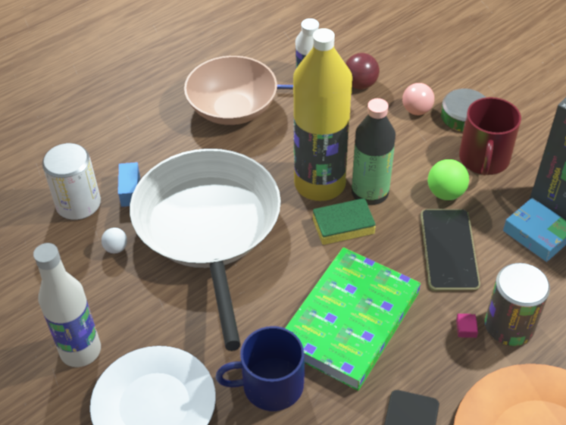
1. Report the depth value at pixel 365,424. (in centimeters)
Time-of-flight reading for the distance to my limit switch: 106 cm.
121
